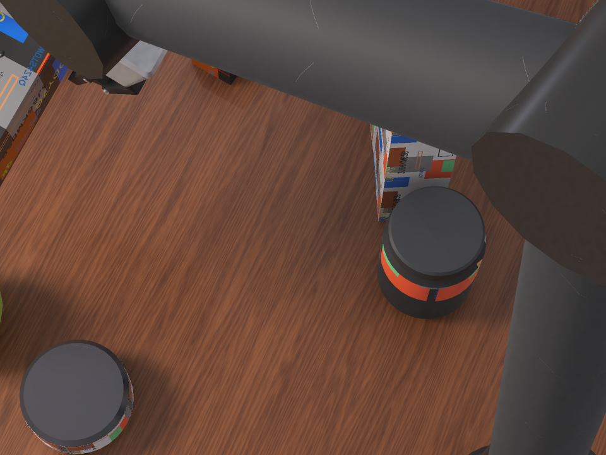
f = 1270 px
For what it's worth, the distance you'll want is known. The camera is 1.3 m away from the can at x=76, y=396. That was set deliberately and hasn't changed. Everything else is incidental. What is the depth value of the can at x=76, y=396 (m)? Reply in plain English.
The camera is 1.3 m from the can at x=76, y=396.
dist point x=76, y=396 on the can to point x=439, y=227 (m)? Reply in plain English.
0.407 m
